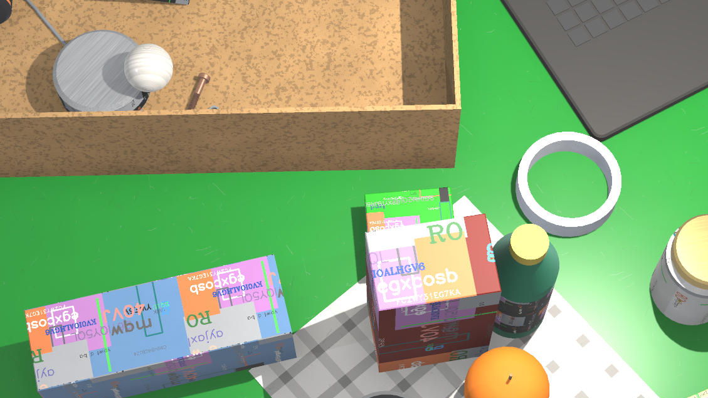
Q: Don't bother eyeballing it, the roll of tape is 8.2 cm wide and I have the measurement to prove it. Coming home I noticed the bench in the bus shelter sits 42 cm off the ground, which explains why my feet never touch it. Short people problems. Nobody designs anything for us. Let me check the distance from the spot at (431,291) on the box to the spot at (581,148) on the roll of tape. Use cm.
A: 25.8 cm
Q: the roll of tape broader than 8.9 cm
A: no
